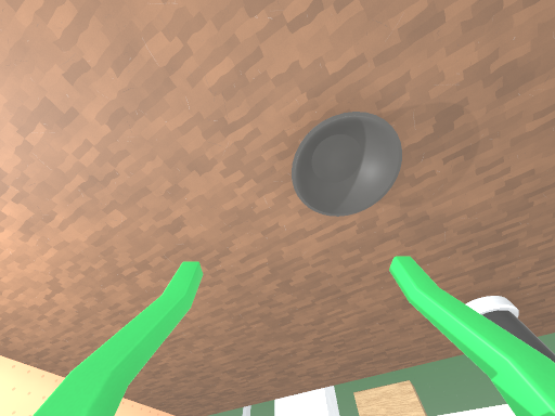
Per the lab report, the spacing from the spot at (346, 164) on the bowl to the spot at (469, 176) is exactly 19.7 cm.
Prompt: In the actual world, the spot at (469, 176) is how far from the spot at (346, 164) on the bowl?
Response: According to the information above, 19.7 cm.

